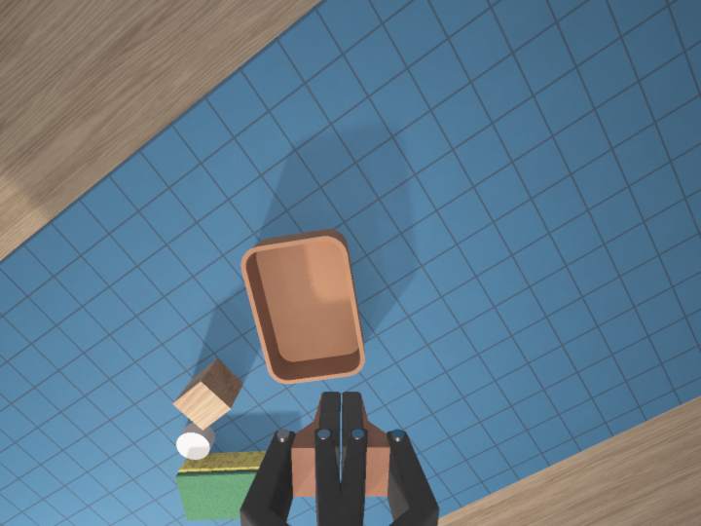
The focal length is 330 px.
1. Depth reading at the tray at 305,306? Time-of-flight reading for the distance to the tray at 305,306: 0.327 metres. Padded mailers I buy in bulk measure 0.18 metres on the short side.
The depth is 0.327 metres.
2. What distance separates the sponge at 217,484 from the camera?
That's 0.355 metres.
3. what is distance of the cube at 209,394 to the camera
That's 0.314 metres.
